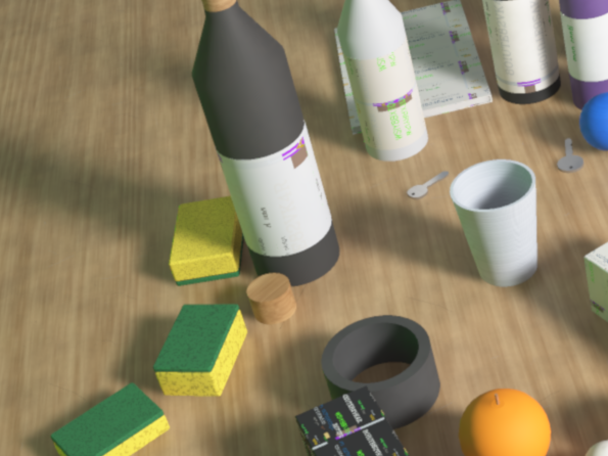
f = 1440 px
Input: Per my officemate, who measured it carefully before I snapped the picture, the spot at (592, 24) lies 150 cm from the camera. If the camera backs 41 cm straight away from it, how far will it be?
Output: 191 cm
